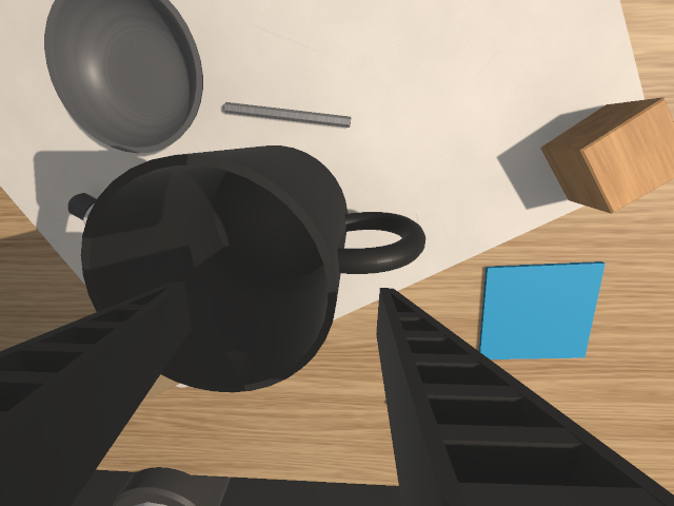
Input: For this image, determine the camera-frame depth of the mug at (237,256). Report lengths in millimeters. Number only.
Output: 214
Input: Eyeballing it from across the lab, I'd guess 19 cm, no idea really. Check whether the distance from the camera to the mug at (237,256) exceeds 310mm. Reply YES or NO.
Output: NO
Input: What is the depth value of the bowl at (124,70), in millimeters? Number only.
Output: 181
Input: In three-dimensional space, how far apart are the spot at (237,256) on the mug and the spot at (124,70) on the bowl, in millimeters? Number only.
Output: 121
